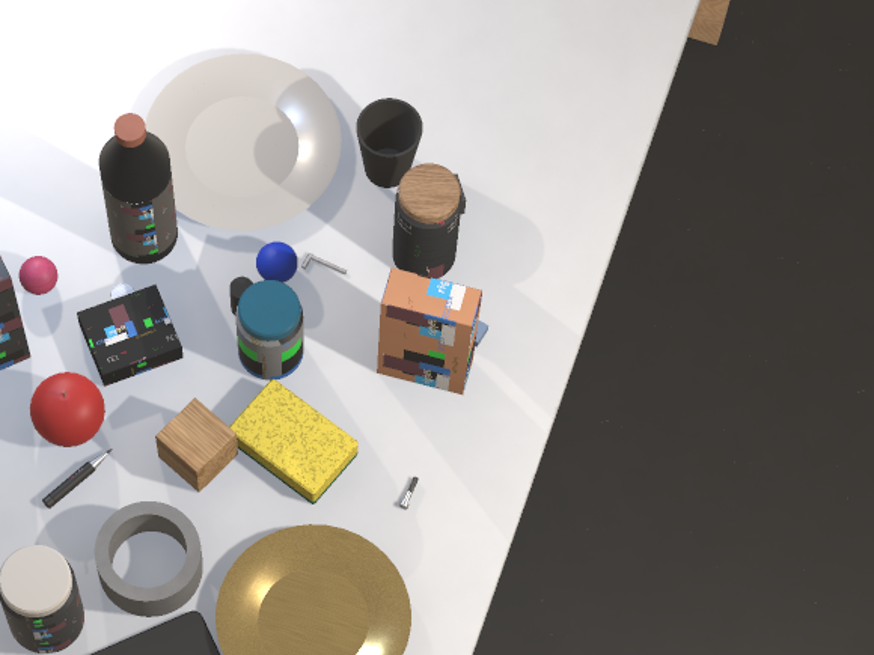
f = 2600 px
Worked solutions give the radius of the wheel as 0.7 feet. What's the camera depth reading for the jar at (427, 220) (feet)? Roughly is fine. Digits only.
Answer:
8
